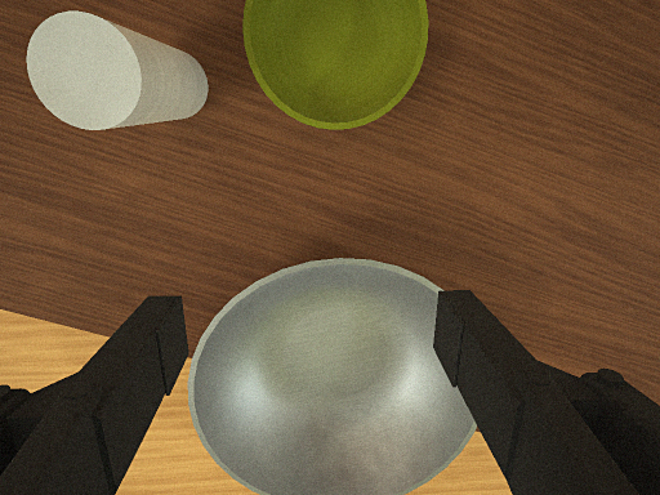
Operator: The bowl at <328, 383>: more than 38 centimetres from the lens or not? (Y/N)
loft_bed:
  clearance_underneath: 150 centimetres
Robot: N.
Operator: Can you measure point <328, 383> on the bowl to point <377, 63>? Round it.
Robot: It's about 18 centimetres.
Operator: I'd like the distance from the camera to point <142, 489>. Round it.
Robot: 29 centimetres from the camera.
